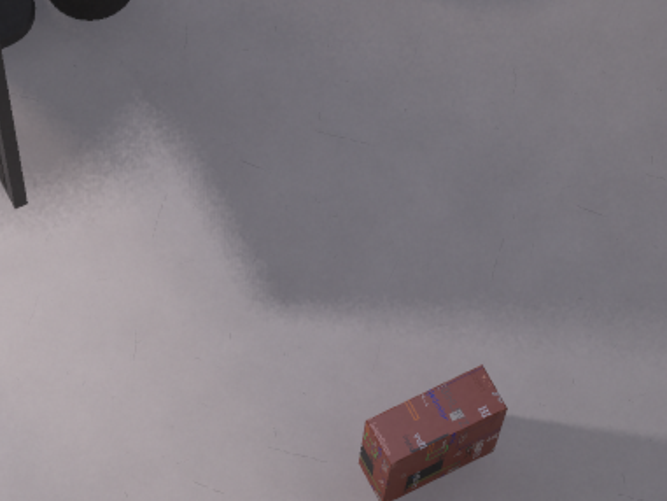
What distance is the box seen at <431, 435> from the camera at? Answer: 1.47 m.
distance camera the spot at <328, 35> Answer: 1.66 m.
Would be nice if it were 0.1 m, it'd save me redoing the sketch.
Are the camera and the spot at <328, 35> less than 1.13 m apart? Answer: Nope.
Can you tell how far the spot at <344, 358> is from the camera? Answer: 1.57 m.
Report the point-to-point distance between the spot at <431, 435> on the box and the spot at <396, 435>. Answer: 0.02 m.
